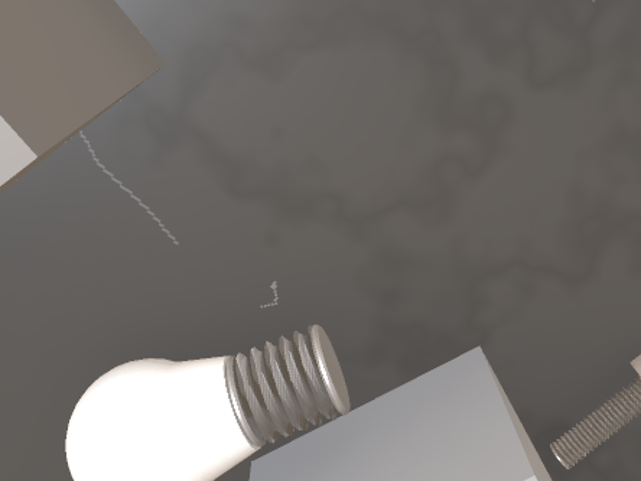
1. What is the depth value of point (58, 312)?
6.4 inches
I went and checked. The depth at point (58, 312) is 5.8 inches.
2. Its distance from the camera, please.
5.8 inches
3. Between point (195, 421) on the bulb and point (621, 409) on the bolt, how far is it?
2.8 inches
